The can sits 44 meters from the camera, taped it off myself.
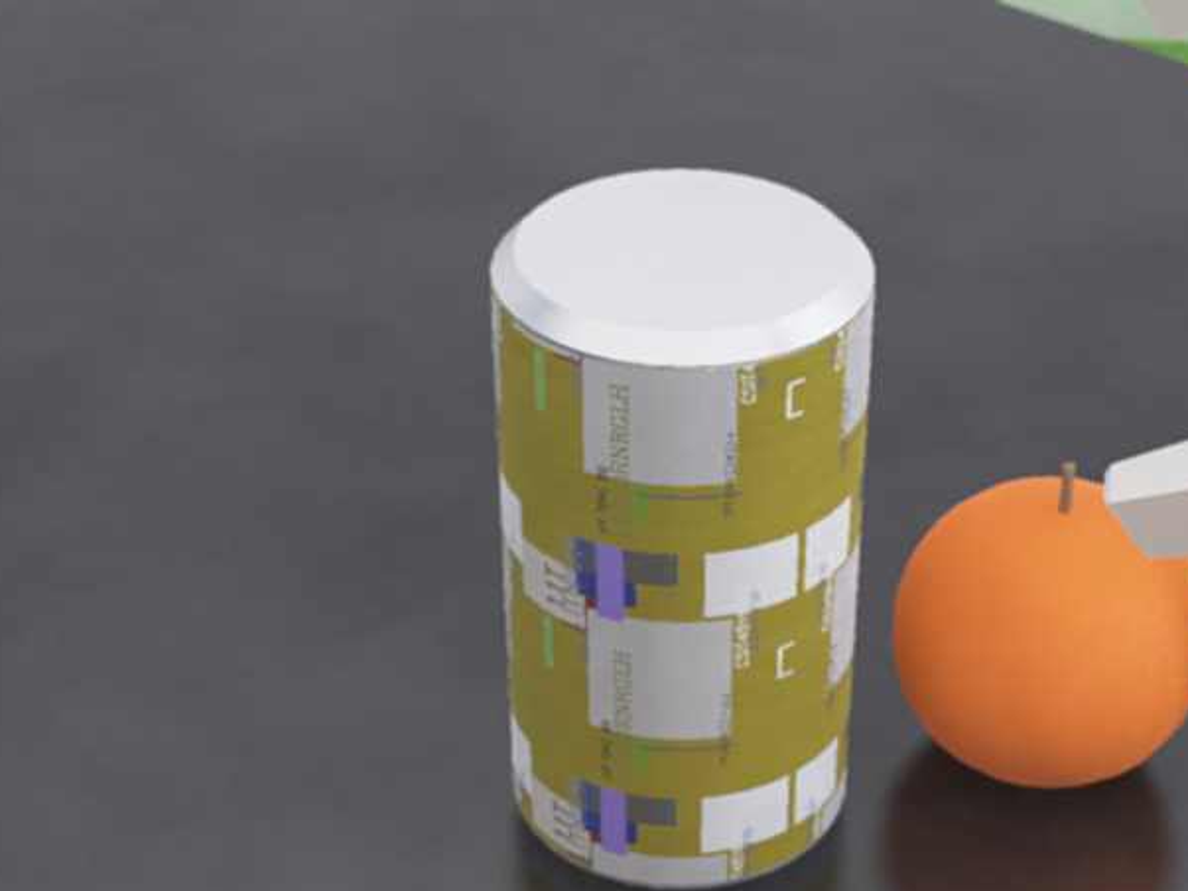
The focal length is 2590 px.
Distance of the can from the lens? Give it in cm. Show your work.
44 meters can't be right, so I'll go by the picture.
True size ≈ 13.3 cm
Edge pixels: (682, 170), (682, 890)
Size in the image = 890 − 170 = 720 px
Depth = focal length × true size / size in the image = 2590 × 13.3 / 720 = 47.8 cm
